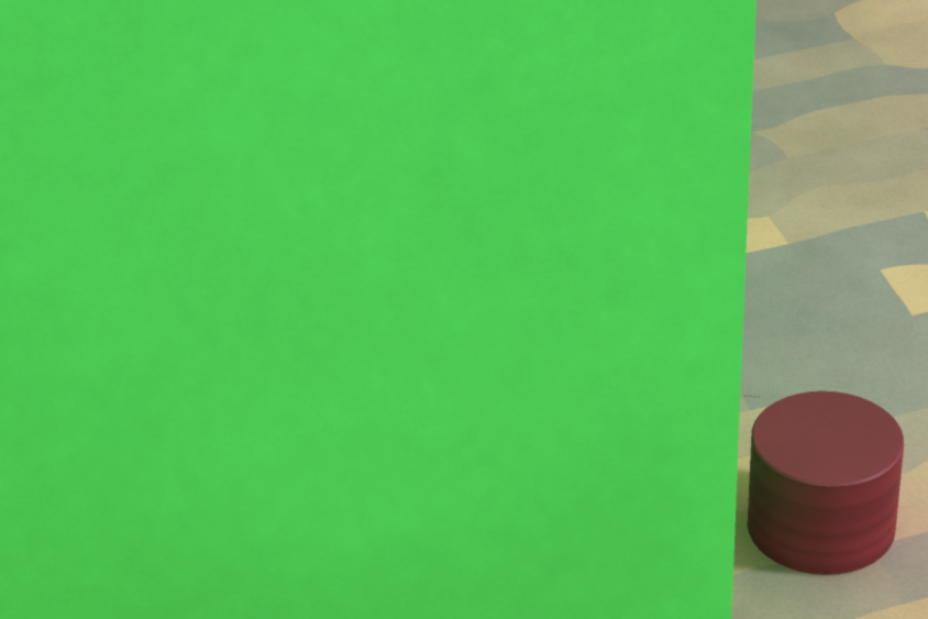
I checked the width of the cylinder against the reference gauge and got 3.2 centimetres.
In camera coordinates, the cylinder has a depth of 47.4 centimetres.
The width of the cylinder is 3.2 centimetres.
